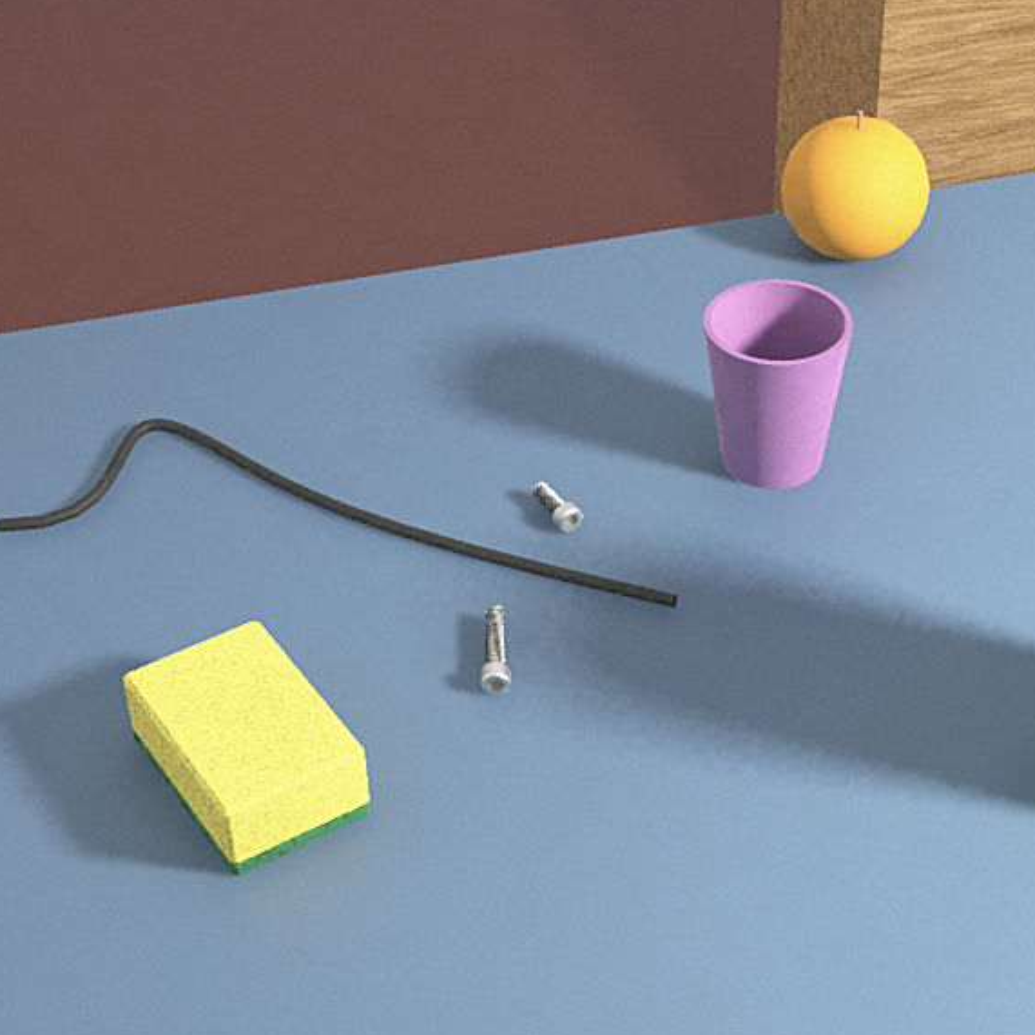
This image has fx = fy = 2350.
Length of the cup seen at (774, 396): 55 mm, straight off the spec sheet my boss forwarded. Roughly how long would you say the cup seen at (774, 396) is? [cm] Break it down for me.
Physical size: about 5.5 cm (from the question)
There's nothing to calculate: the length is 5.5 cm.
